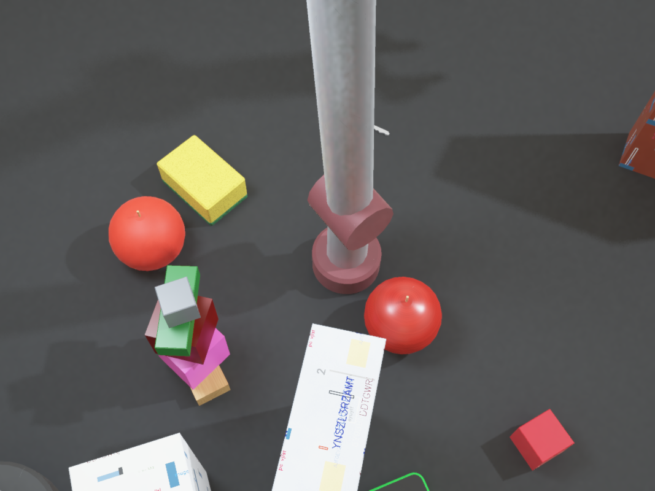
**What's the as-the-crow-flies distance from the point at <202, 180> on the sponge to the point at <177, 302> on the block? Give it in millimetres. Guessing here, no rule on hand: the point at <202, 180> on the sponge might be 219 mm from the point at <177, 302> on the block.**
About 250 mm, straight-line.

